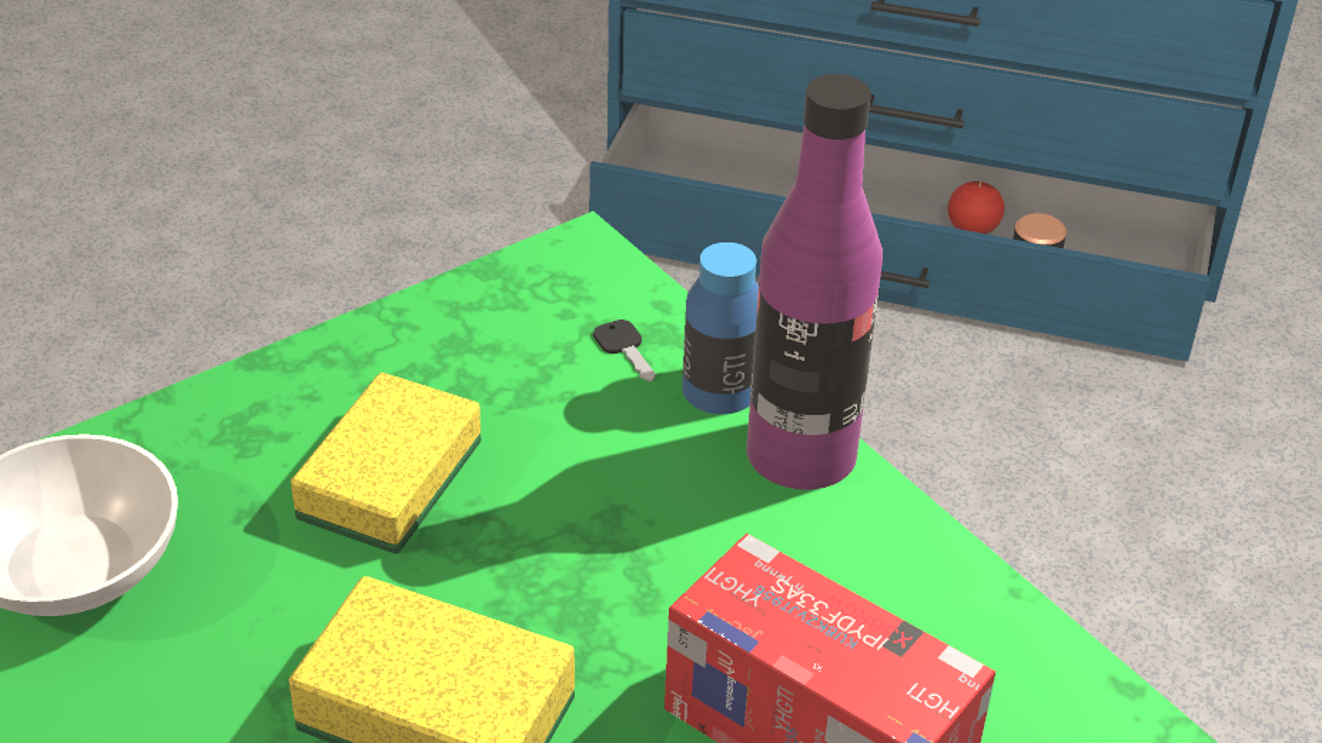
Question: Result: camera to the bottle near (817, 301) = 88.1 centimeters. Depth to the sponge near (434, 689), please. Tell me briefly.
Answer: Depth: 82.2 centimeters.

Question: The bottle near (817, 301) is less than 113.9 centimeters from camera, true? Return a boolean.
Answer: True

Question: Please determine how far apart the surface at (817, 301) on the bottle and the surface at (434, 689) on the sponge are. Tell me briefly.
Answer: 24.7 centimeters

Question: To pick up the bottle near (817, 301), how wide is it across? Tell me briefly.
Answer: 5.3 centimeters wide.

